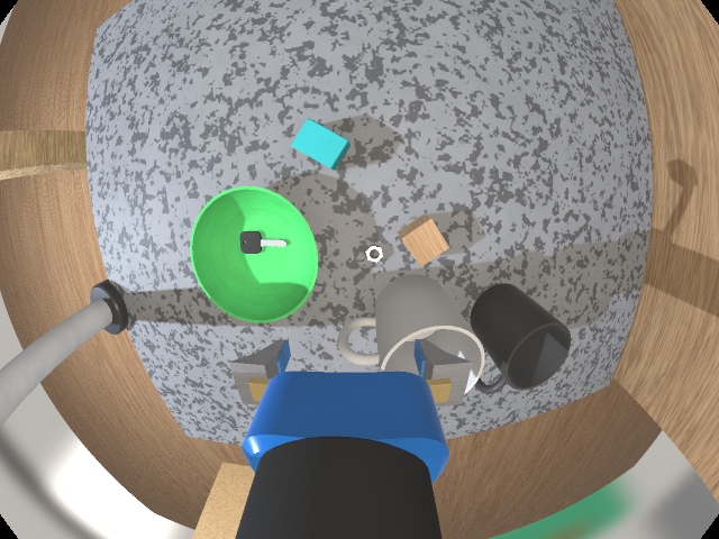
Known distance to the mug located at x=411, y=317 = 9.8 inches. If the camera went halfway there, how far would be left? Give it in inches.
4.9 inches.
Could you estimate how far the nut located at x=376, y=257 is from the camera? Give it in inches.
13.3 inches.
